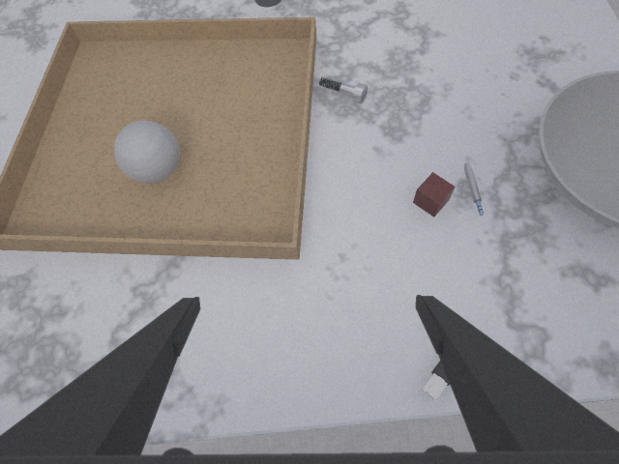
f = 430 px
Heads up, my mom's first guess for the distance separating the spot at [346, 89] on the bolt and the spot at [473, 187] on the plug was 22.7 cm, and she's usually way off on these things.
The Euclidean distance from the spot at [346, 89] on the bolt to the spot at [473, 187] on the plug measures 15.9 cm.
